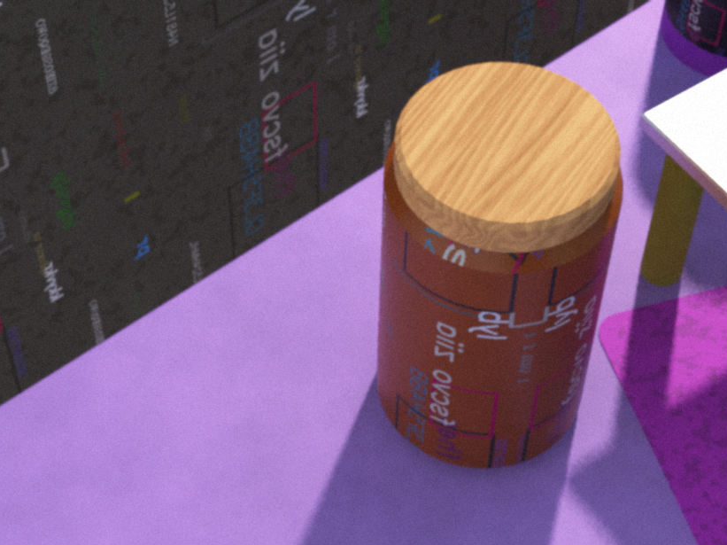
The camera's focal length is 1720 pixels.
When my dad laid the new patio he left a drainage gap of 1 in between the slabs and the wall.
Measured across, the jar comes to 3.1 in.
